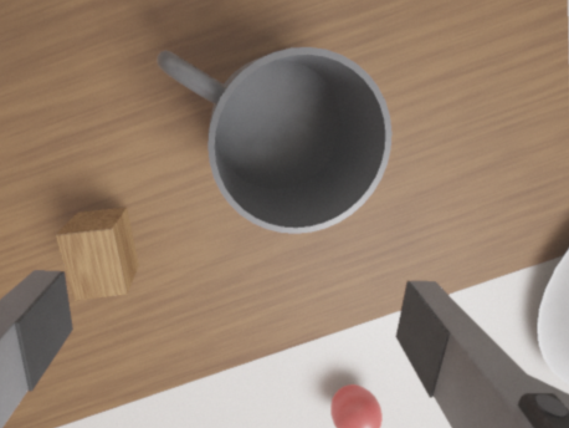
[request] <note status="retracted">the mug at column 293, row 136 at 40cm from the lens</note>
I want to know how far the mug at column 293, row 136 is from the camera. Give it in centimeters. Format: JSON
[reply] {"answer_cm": 25}
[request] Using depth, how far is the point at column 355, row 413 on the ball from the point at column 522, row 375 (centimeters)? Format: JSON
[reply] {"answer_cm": 25.9}
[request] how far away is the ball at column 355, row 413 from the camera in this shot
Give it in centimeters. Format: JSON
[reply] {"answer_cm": 30.8}
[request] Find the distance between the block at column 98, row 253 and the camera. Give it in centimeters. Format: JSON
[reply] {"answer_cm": 21.8}
